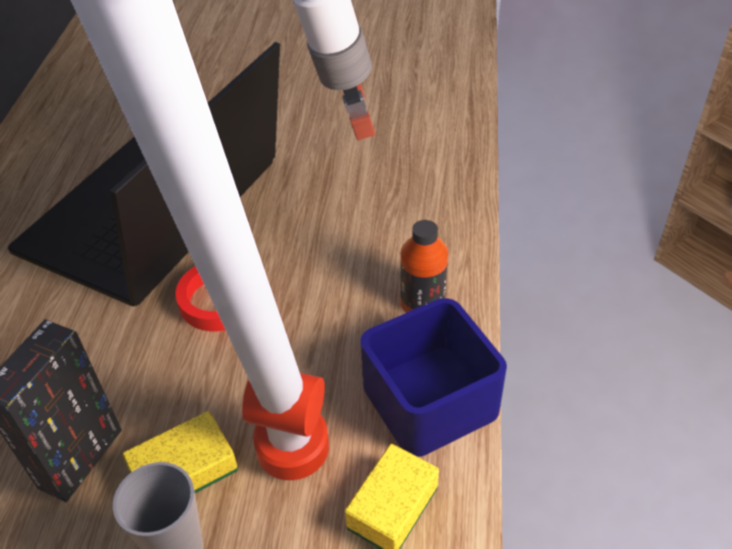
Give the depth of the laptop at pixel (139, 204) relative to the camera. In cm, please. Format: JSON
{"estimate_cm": 93}
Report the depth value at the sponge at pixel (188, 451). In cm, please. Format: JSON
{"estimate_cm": 85}
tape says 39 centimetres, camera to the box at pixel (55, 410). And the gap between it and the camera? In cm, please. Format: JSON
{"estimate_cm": 39}
